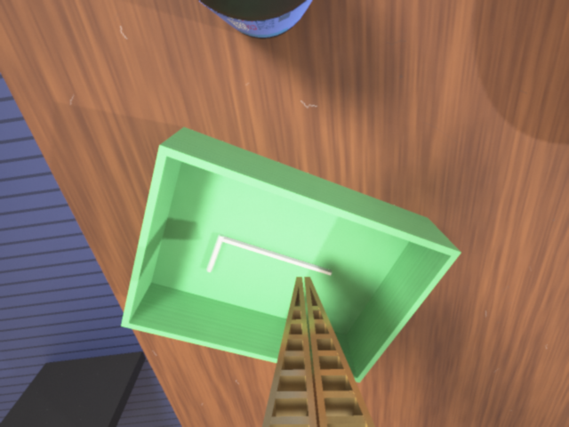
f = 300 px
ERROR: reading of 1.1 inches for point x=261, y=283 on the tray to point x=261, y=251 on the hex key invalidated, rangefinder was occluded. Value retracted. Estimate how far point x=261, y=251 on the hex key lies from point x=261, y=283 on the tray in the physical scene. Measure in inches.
About 1.2 inches.

